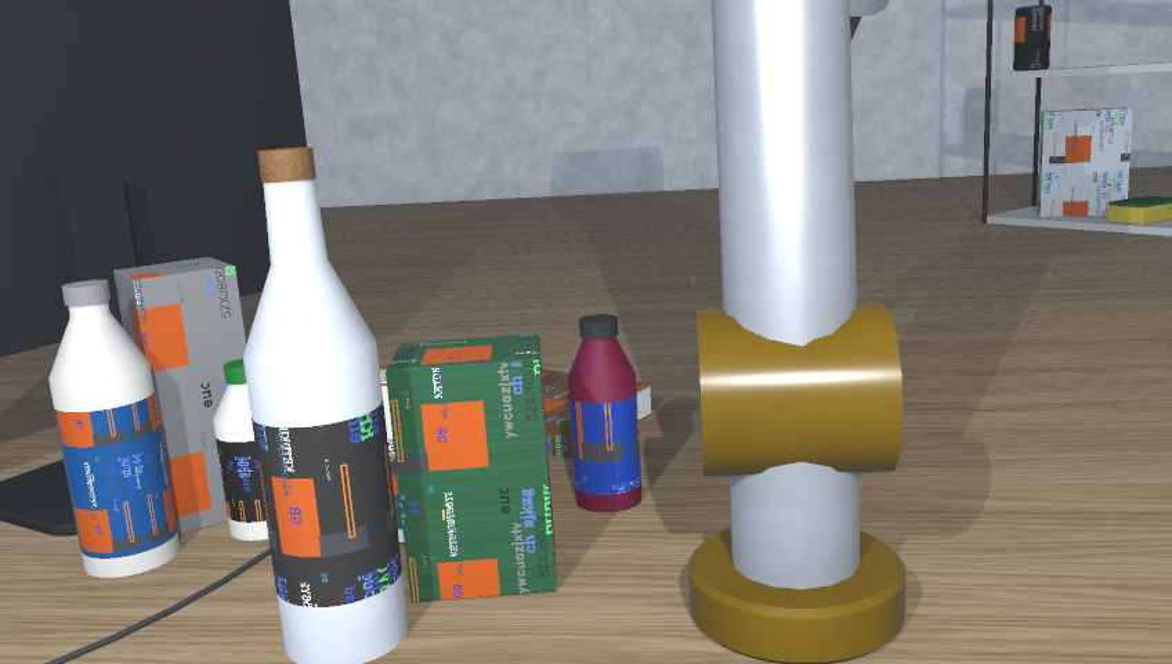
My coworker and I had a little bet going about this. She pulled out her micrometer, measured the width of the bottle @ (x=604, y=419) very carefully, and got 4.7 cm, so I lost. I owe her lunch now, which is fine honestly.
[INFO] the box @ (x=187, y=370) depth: 75 cm
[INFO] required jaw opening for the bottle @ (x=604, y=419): 4.7 cm
